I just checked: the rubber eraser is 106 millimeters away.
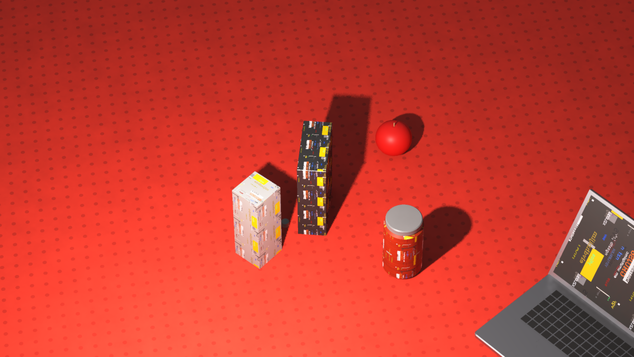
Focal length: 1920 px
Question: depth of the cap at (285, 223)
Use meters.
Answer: 4.16

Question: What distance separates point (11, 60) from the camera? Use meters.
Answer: 4.53

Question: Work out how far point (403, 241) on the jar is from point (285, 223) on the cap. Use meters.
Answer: 0.31

